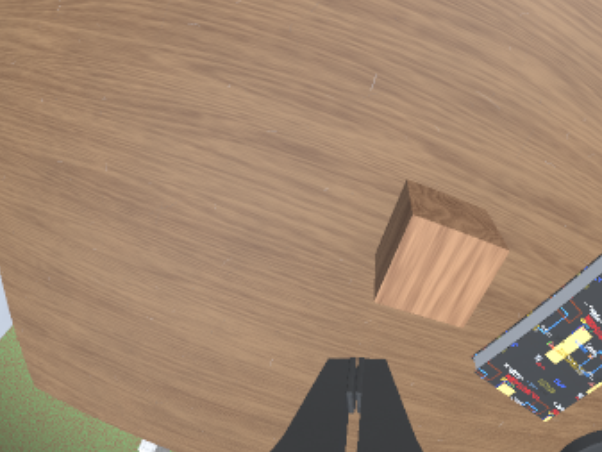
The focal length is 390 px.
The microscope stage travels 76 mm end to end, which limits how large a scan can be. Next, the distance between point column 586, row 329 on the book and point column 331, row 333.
Around 202 mm
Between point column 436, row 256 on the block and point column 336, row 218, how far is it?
Around 80 mm
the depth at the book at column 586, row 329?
Around 227 mm
